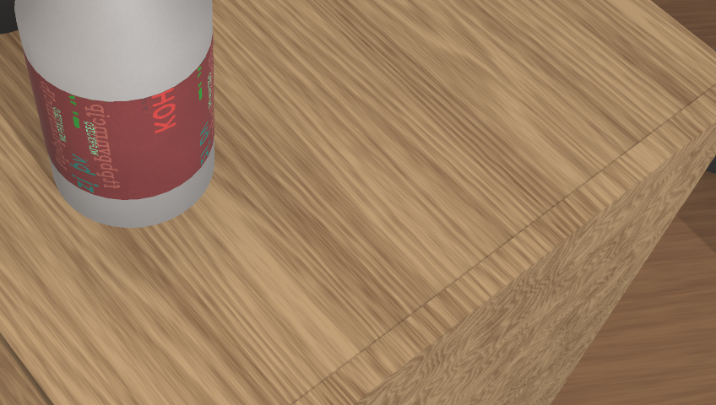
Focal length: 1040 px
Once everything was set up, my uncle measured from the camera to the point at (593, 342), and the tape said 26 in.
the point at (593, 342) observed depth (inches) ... 26
